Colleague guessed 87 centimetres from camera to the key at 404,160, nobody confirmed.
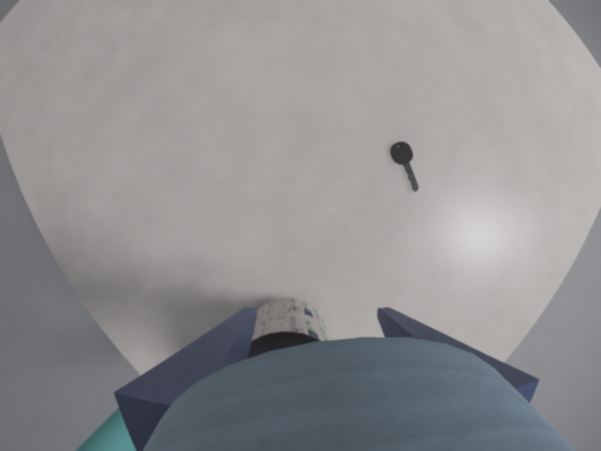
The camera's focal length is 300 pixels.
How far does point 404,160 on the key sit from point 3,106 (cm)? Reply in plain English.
Straight line: 57.9 centimetres.
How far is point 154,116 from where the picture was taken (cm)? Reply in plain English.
It's roughly 27.6 centimetres from the lens.
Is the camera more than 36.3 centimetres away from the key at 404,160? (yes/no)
No.
